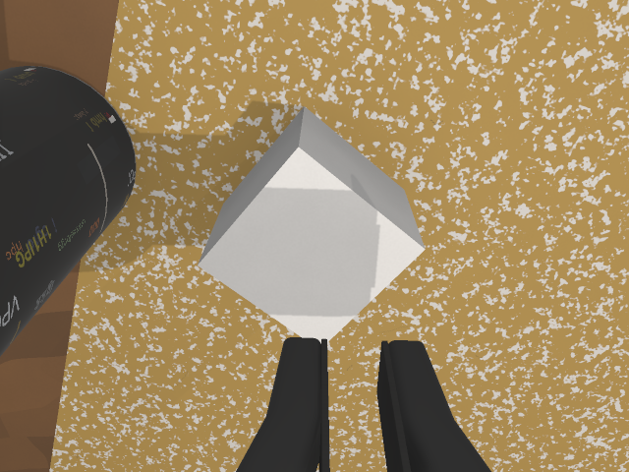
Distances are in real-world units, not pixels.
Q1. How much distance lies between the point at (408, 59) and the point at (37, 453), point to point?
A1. 10.4 inches.

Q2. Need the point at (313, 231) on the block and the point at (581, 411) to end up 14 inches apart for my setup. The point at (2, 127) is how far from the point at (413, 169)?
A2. 5.5 inches.

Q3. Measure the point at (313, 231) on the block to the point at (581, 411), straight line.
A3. 7.2 inches.

